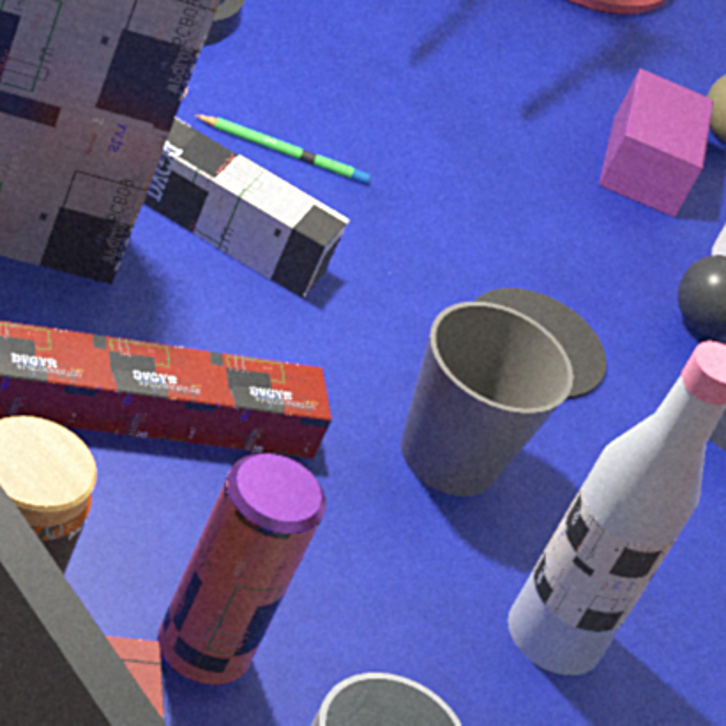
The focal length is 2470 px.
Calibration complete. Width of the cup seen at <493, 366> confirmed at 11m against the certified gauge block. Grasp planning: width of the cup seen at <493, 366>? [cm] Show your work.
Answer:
11m can't be right, so I'll go by the picture.
Distance from the camera ≈ 146.2 cm
Edge pixels: (417, 383), (547, 419)
Size in pixels = sqrt((547 - 417)^2 + (419 - 383)^2) = 135 px
Physical size = distance from the camera * size in pixels / focal length = 146.2 * 135 / 2470 = 8.0 cm
